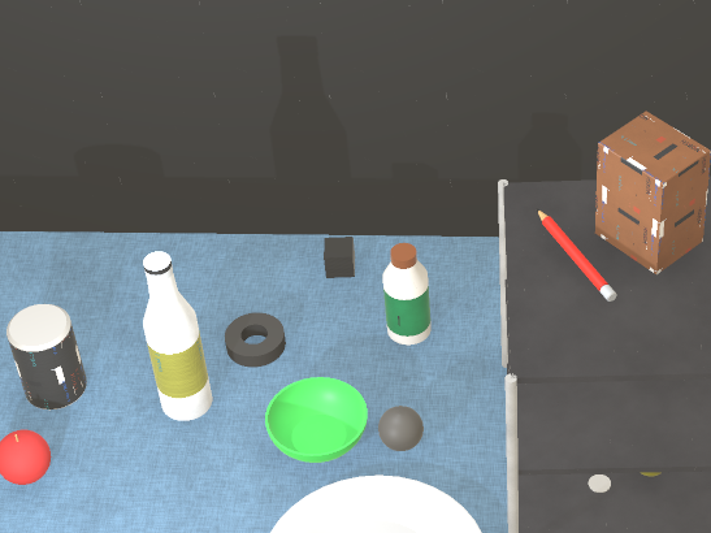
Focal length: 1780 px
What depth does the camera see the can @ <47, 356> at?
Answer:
2 metres.
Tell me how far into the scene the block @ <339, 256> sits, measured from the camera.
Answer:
2.2 metres.
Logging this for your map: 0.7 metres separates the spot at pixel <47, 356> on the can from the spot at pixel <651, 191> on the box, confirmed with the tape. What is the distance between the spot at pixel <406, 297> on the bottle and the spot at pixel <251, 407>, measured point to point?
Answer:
0.2 metres.
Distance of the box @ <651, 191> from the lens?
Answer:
1.6 metres.
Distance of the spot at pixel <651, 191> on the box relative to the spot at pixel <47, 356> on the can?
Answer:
0.7 metres.
